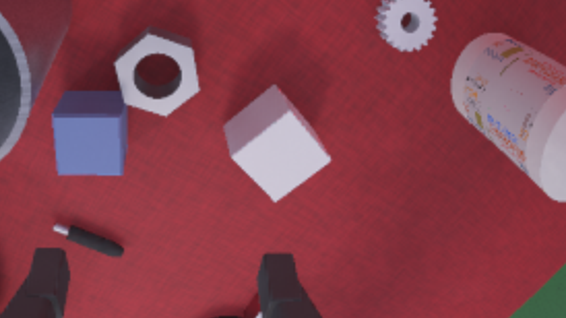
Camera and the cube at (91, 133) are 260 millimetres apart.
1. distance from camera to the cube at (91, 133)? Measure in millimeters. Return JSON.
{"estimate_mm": 260}
